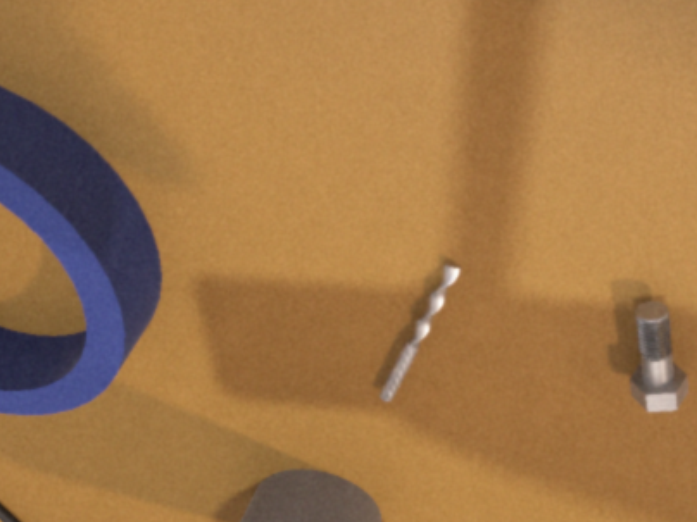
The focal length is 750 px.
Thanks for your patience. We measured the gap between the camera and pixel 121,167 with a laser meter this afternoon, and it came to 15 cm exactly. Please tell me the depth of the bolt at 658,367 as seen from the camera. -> 14.1 cm
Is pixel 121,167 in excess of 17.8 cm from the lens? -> No
